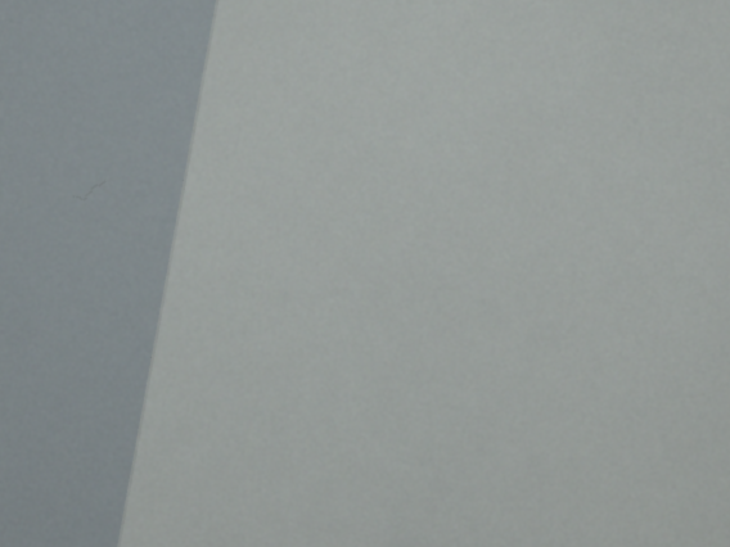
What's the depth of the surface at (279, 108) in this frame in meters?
0.141m
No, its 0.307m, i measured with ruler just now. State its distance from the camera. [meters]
0.307m
